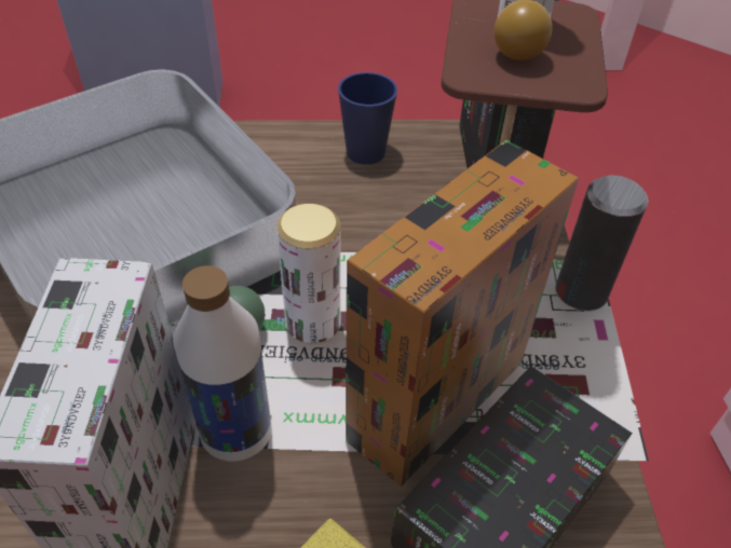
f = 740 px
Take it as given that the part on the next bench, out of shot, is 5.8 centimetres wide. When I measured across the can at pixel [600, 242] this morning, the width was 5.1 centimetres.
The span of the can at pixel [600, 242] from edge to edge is 5.1 centimetres.
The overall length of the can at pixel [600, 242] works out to 13.6 centimetres.
